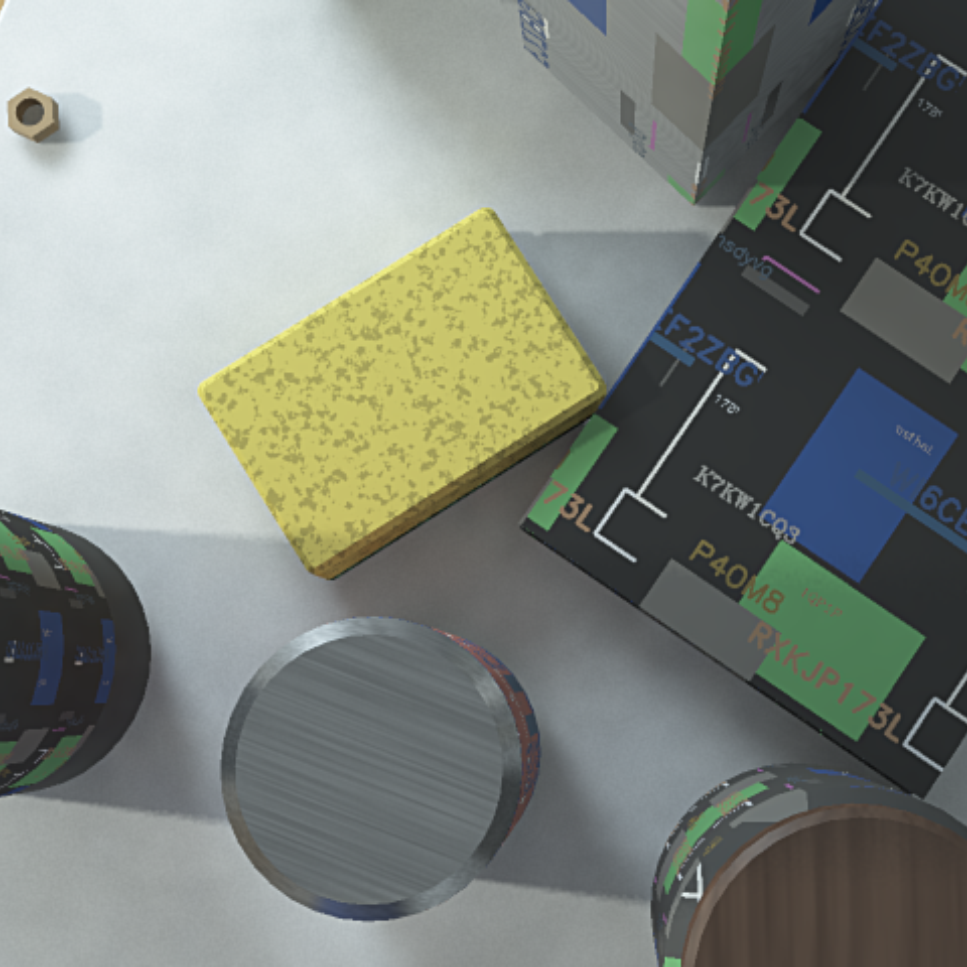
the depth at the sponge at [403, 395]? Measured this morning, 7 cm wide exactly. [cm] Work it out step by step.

Physical span = 7.0 cm (as stated)
Endpoints: (342, 294), (467, 494)
Apparent span = √((467 - 342)² + (494 - 294)²) = 236 px
Focal length ≈ 1950 px
Distance from the camera = focal length · physical span / apparent span = 1950 · 7.0 / 236 = 57.8 cm
